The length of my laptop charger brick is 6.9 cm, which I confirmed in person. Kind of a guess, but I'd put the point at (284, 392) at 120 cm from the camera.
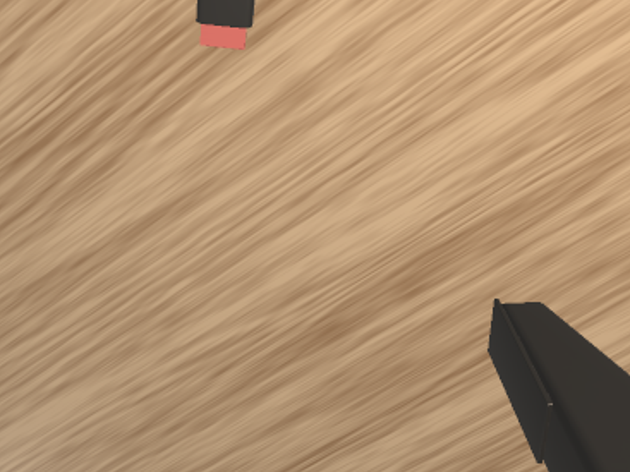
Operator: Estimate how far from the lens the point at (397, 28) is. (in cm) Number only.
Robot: 39.3
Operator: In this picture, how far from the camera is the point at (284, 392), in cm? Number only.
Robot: 49.5
